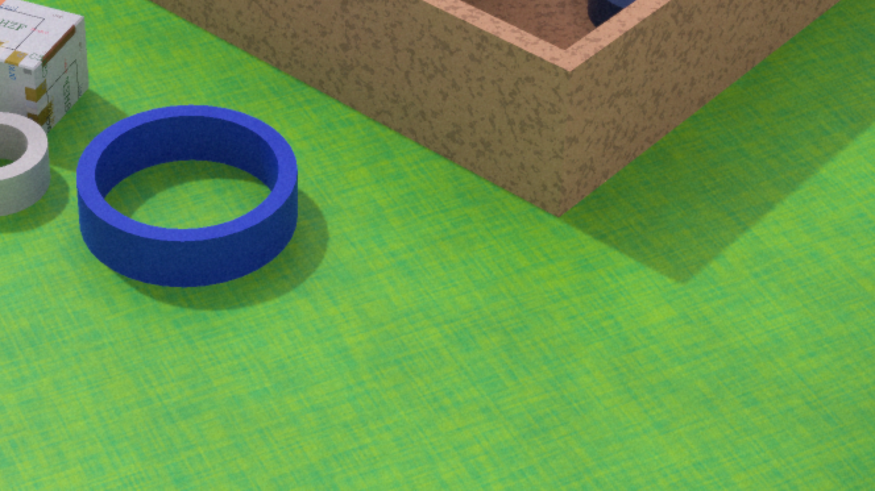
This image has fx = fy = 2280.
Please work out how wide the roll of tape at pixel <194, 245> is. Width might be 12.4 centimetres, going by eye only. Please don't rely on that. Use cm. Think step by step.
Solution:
Distance ≈ 92.8 cm
Endpoints: (78, 196), (297, 196)
Size in the image = 297 − 78 = 219 px
Physical size = distance × size in the image ÷ focal length = 92.8 × 219 ÷ 2280 = 8.9 cm
